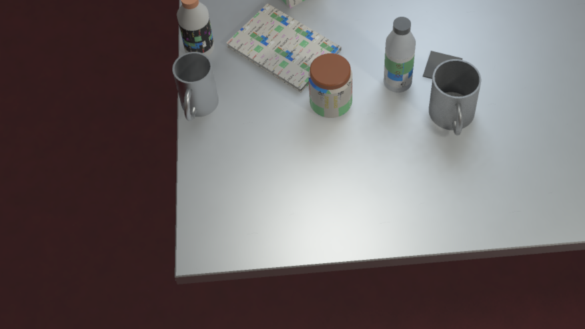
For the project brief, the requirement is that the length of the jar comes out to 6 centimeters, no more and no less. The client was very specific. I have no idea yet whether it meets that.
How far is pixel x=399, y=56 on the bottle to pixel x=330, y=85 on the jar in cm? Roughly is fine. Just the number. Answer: 13
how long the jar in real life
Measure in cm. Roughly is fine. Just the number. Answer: 11
